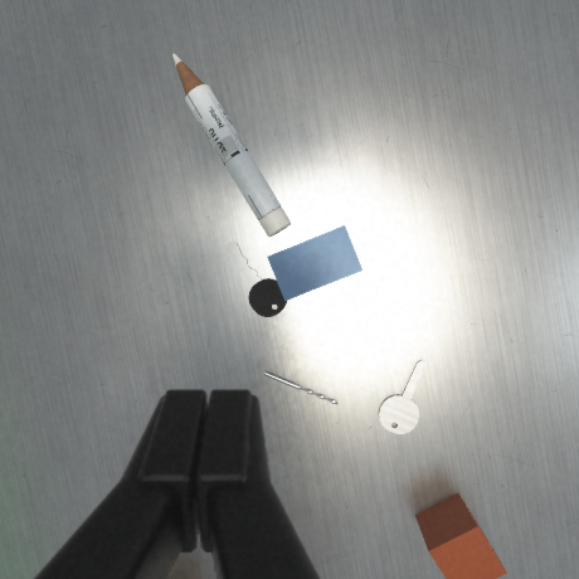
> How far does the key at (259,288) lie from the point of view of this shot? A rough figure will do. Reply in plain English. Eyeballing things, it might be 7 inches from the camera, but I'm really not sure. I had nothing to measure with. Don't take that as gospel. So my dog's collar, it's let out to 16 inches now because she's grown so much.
The key at (259,288) sits about 11 inches away.
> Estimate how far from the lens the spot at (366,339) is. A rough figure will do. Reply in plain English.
11 inches.
